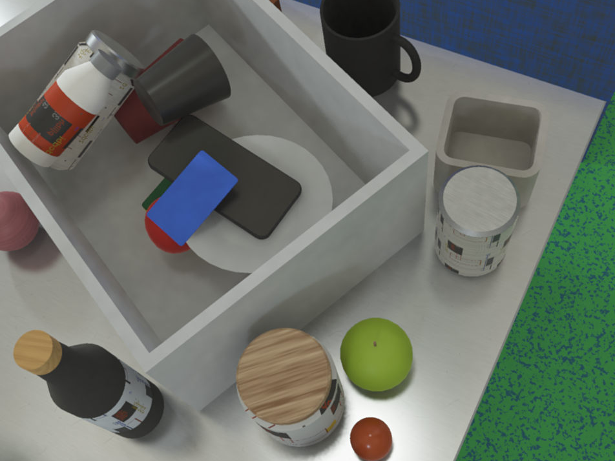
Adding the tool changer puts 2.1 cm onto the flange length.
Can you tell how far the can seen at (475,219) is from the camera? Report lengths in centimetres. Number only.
67.7

